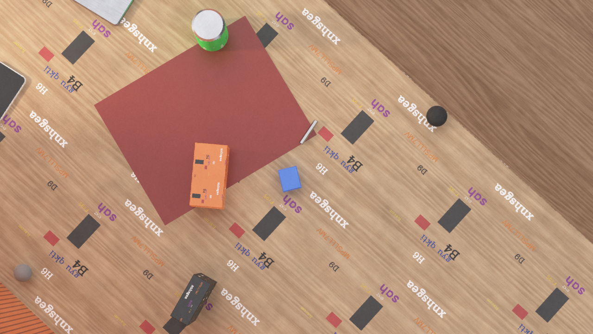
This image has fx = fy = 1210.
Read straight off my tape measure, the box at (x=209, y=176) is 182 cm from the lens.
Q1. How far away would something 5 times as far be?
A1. 910 cm.

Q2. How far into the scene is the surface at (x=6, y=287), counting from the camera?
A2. 186 cm.

